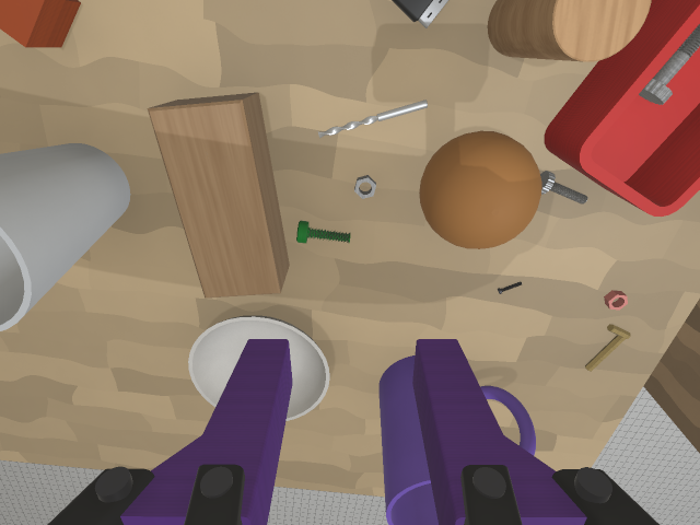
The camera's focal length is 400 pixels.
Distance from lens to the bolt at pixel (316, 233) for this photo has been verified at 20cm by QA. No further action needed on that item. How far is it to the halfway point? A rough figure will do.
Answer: That comes to 10cm.
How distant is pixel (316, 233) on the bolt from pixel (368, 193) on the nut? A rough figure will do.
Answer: I get 3cm.
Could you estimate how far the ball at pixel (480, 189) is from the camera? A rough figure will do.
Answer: The camera is 15cm from the ball at pixel (480, 189).
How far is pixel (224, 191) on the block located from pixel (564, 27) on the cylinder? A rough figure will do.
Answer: I get 13cm.
